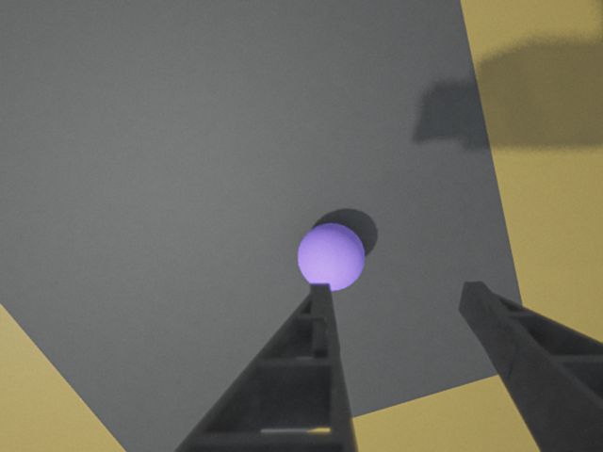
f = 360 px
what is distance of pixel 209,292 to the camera 26.5 cm
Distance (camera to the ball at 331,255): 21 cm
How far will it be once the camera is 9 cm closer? 12 cm
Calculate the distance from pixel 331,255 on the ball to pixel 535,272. 16.3 cm
